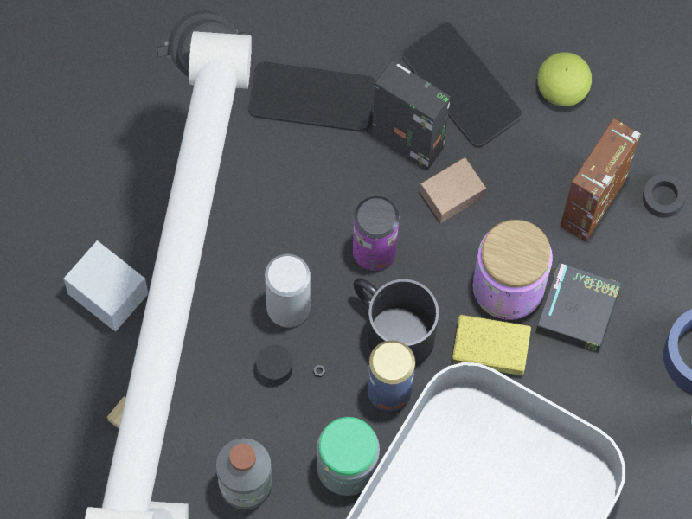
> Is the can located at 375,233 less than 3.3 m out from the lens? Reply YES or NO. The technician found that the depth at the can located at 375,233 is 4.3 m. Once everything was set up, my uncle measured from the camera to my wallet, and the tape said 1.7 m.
NO
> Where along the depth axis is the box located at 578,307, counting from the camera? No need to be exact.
4.4 m
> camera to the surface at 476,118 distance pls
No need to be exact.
4.5 m
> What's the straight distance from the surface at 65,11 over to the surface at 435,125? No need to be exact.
0.7 m
